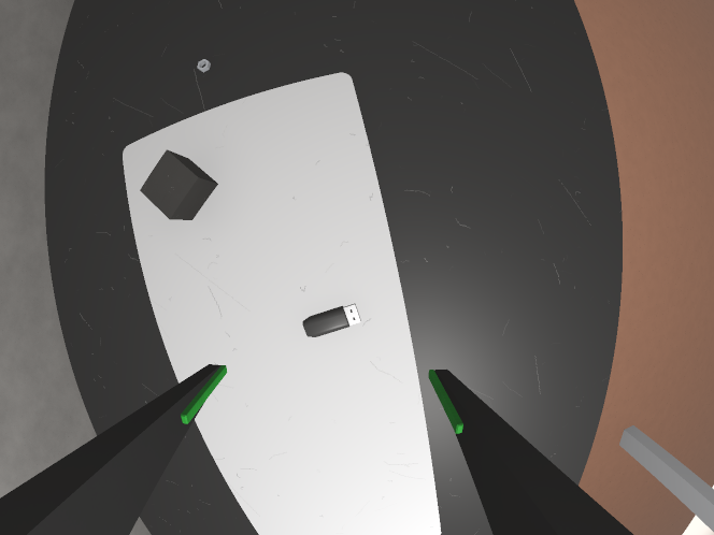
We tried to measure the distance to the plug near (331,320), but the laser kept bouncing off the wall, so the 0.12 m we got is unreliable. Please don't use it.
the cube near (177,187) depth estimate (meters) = 0.19
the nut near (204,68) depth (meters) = 0.21
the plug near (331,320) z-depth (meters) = 0.23
